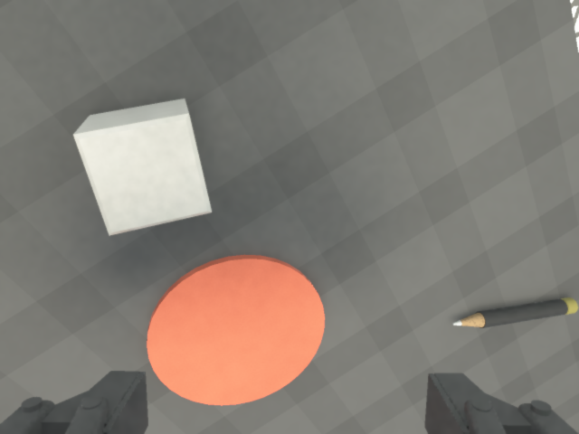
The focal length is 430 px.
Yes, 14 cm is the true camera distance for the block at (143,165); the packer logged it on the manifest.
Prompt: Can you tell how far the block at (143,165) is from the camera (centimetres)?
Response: 14 cm from the camera.

